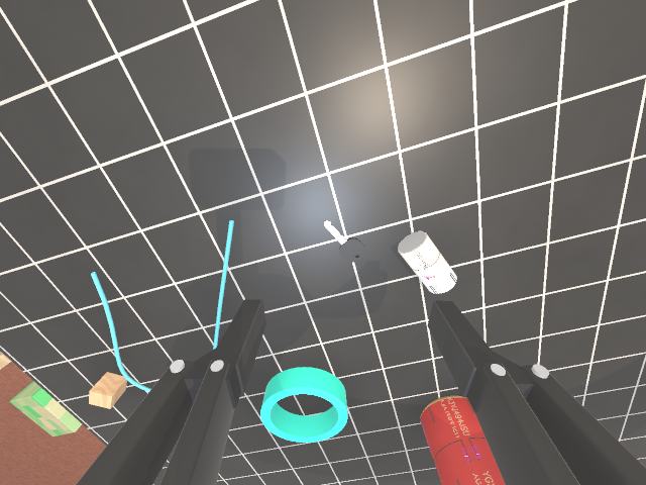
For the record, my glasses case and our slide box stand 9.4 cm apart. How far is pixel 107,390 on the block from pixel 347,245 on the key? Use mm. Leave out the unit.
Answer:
304
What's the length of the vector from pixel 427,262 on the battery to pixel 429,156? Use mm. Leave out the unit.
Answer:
81
